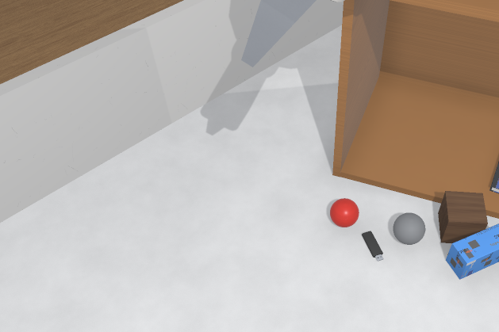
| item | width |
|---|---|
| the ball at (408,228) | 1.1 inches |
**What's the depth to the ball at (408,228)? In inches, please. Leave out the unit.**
18.5

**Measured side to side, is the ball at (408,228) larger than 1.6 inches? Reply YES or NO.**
NO

